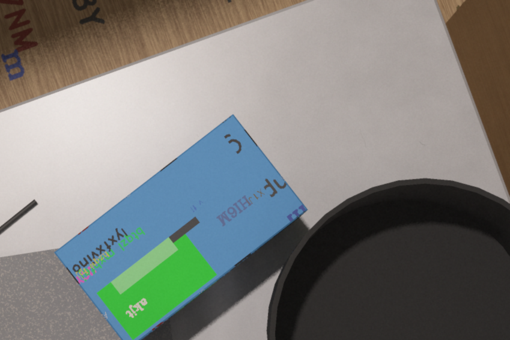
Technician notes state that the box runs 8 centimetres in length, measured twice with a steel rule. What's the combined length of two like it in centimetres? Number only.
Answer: 16
